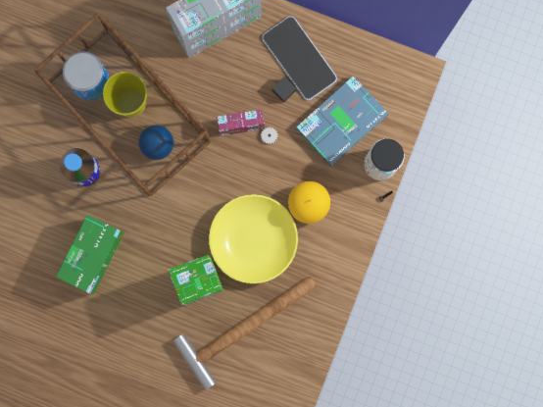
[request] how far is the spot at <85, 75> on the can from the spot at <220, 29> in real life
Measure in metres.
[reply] 0.26 m or so.
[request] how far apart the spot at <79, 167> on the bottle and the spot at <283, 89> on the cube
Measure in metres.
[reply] Straight line: 0.42 m.
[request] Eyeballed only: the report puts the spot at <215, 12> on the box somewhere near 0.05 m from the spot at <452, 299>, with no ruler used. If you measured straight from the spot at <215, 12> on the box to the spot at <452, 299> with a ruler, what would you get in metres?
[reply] Looks like 1.15 m.
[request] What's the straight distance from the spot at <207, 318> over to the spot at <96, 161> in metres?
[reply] Around 0.36 m.
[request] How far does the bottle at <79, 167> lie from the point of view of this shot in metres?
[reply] Approximately 2.26 m.
